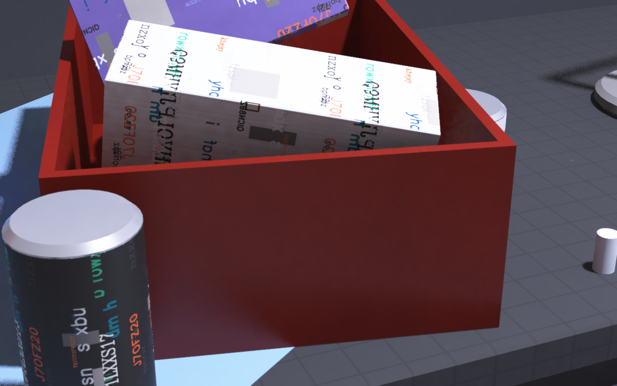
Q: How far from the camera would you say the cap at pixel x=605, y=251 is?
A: 66.1 cm
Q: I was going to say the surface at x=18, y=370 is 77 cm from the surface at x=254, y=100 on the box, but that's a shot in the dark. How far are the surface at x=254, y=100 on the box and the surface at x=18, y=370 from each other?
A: 20.4 cm
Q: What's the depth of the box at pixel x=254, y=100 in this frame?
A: 56.3 cm
